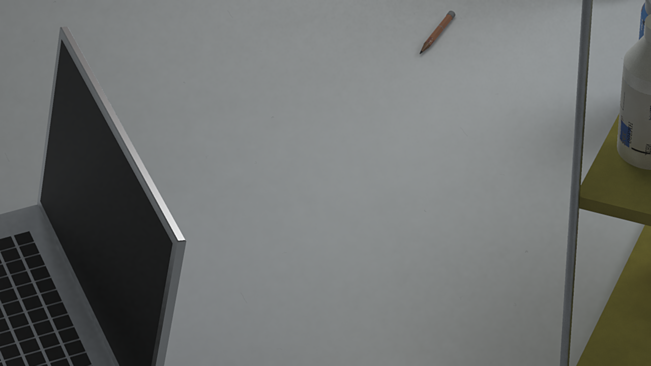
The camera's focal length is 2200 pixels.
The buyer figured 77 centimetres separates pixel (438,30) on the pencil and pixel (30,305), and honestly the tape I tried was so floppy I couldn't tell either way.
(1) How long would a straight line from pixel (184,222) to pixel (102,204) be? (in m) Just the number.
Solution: 0.19
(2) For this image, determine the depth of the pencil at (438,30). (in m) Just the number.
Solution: 2.45
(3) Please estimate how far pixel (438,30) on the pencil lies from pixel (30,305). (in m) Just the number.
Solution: 0.6
